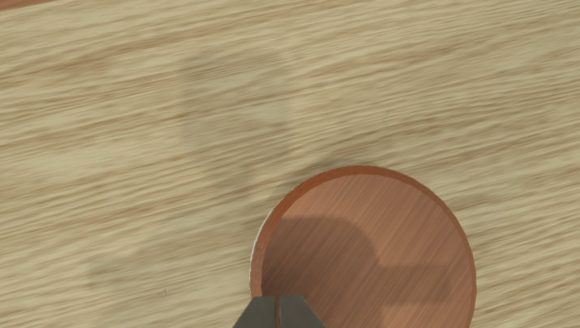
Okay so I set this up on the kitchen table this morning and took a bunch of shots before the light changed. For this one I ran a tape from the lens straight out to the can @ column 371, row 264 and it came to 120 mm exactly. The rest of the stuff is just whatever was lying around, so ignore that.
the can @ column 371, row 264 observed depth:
120 mm.
